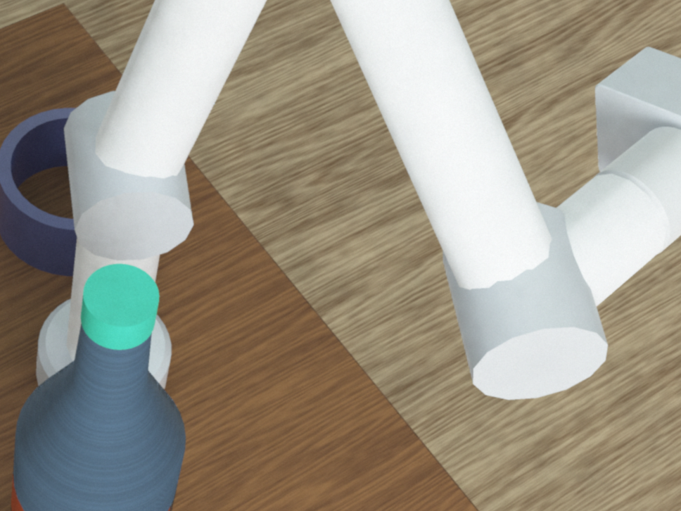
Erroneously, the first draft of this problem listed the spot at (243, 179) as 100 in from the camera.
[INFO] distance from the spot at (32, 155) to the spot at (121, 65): 46 in.
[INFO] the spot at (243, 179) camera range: 84.5 in.
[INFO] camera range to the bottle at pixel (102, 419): 28.8 in.
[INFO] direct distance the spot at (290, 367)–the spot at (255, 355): 0.9 in.
